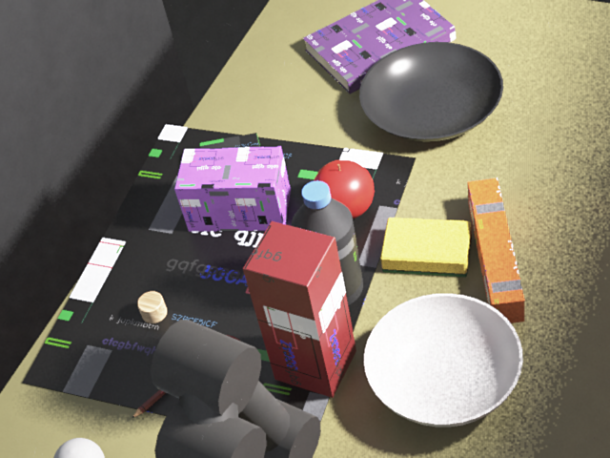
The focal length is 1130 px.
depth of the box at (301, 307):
114.6 centimeters
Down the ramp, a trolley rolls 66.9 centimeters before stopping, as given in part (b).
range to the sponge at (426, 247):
135.1 centimeters
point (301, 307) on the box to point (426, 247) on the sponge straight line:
26 centimeters
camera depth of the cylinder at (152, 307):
135.3 centimeters
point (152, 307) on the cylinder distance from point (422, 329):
32.5 centimeters
